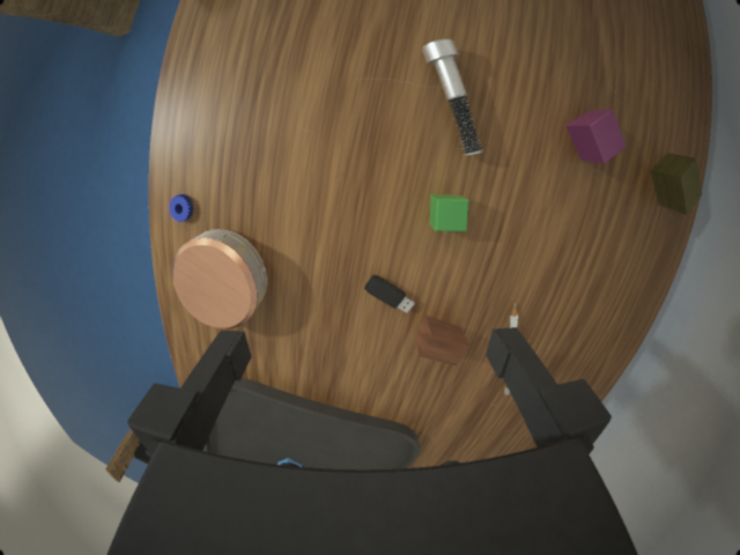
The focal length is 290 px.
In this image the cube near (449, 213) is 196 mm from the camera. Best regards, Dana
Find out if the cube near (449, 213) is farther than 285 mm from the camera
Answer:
no
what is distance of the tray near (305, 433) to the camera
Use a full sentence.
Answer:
Measured from the camera, the tray near (305, 433) is 335 mm away.
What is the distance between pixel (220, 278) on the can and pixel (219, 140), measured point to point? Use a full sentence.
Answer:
In the real scene, pixel (220, 278) on the can and pixel (219, 140) are separated by 114 mm, point to point.
